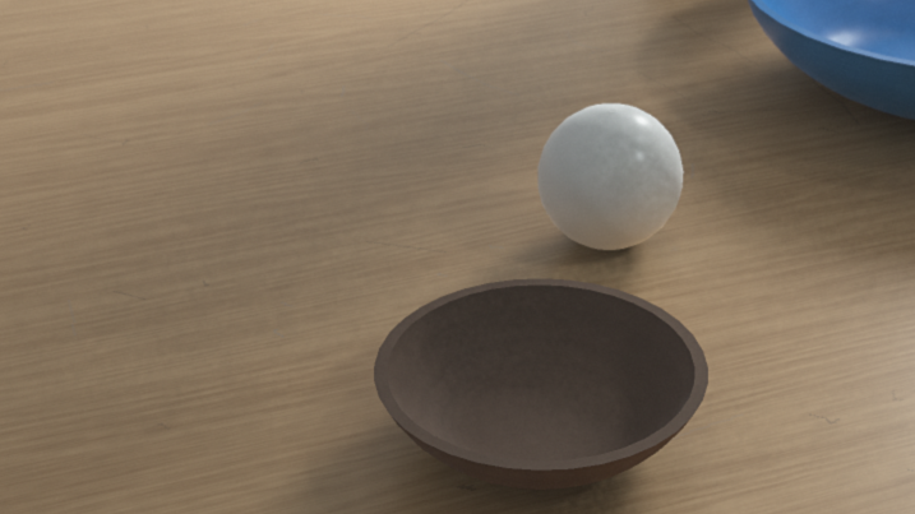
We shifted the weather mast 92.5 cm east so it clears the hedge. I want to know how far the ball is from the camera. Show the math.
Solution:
Actual size ≈ 3.8 cm
Edge pixels: (558, 228), (661, 125)
Size in pixels = √((661 − 558)² + (228 − 125)²) = 146 px
Focal length ≈ 1510 px
Depth = focal length × actual size ÷ size in pixels = 1510 × 3.8 ÷ 146 = 39.3 cm
